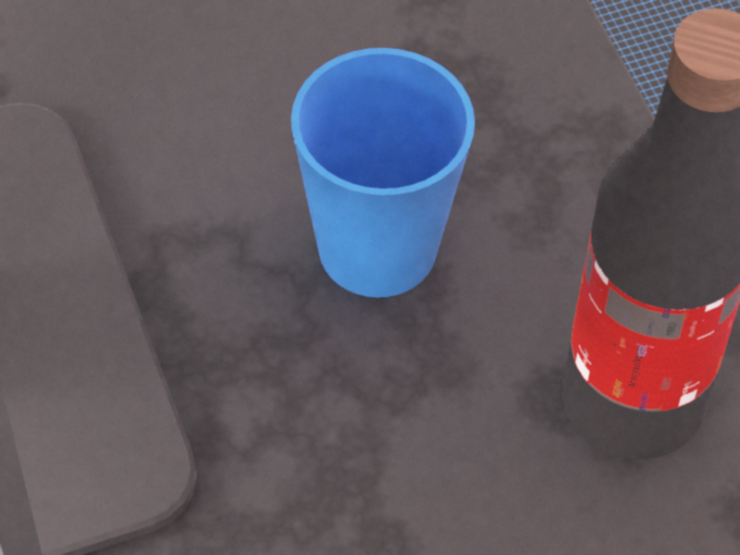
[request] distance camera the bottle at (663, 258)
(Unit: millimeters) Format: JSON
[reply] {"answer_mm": 778}
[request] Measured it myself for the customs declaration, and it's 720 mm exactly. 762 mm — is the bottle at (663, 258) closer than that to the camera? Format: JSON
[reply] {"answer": true}
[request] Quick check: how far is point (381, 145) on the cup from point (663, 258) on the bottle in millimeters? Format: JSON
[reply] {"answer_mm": 176}
